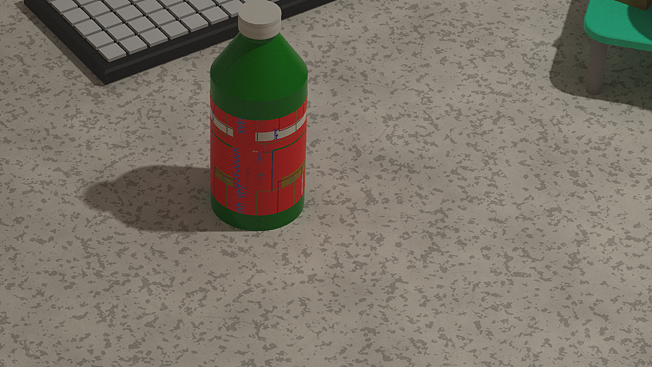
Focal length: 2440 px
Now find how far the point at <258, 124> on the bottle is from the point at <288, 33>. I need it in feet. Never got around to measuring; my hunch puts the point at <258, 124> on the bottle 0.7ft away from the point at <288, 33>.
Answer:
~0.9ft.
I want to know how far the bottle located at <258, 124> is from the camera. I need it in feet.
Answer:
~5.6ft.
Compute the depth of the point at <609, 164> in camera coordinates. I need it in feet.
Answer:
~6.1ft.
